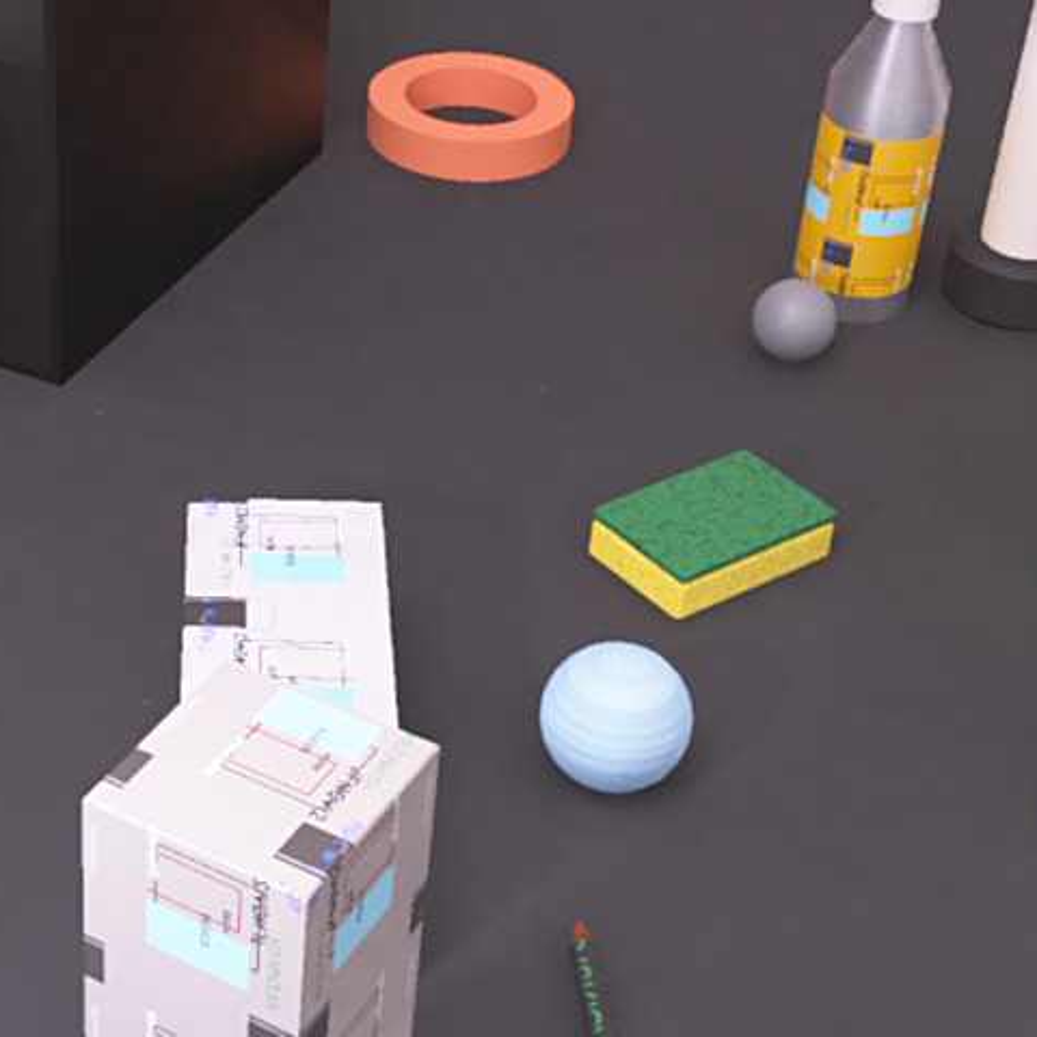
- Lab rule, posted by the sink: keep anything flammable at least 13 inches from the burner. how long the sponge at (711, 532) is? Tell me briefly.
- About 3.7 inches.
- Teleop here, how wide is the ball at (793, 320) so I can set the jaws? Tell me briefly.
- Probably around 1.5 inches.
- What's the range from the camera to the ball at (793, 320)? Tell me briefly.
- Approximately 45.5 inches.
